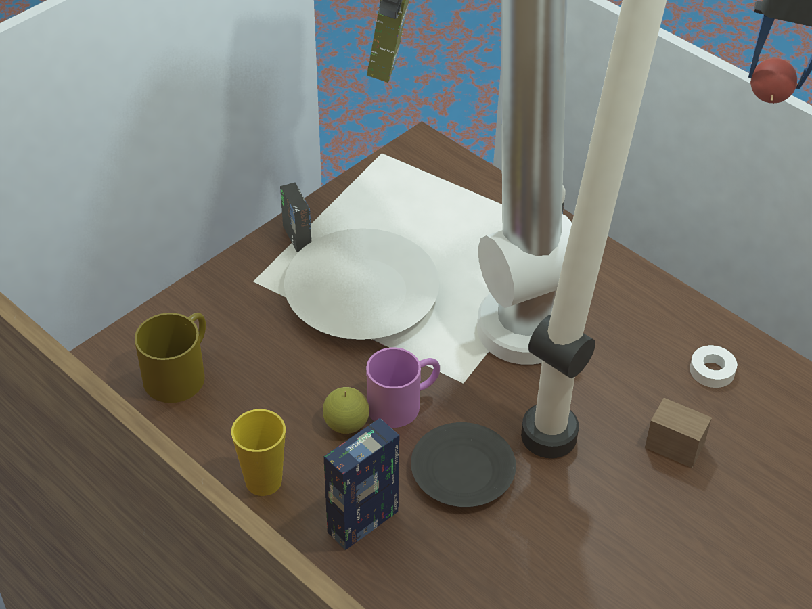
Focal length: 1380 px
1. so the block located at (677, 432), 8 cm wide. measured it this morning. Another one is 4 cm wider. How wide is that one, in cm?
12 cm.
